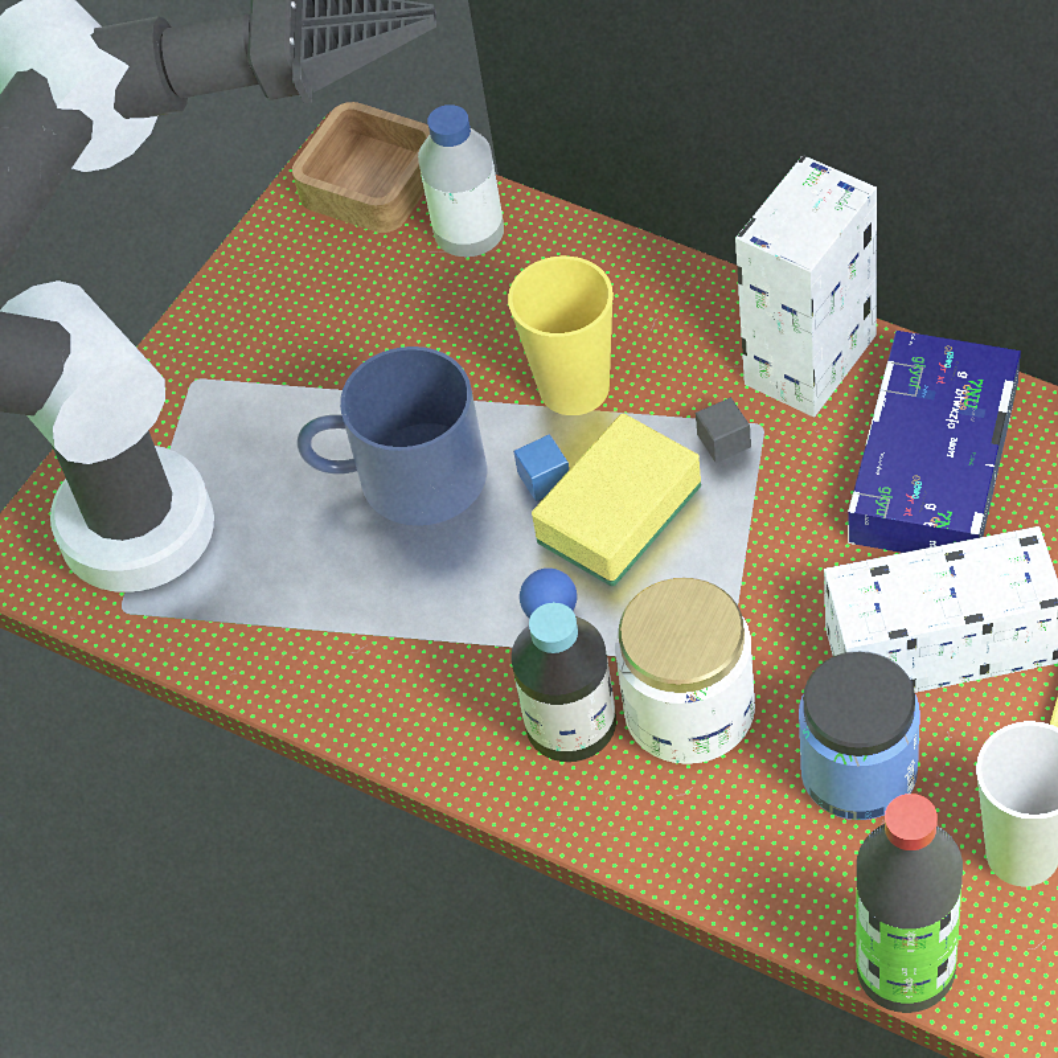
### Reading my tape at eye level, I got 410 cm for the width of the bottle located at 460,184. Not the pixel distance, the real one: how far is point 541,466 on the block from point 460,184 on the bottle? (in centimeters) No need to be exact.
~24 cm

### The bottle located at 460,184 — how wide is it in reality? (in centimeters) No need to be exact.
Roughly 5 cm. The 410 cm figure must have the wrong number or unit.

